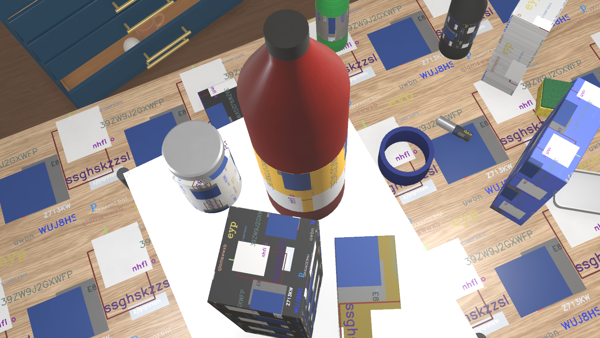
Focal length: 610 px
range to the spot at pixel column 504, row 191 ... 97 cm.
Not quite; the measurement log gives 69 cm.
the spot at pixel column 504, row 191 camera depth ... 69 cm.
